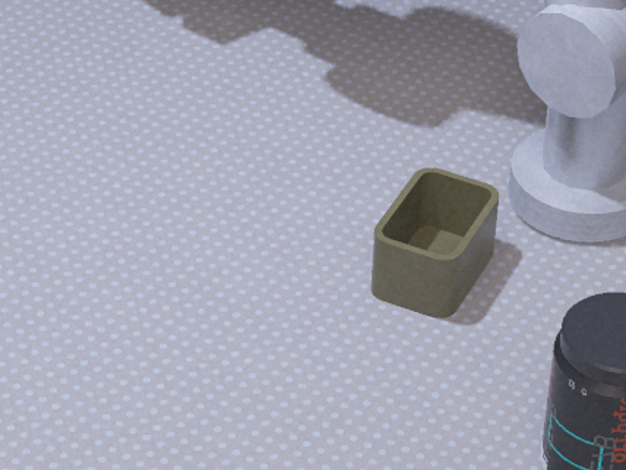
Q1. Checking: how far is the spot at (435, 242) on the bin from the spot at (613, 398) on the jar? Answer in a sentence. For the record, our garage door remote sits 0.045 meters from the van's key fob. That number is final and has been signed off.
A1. The segment joining the spot at (435, 242) on the bin and the spot at (613, 398) on the jar has a length of 0.3 meters.

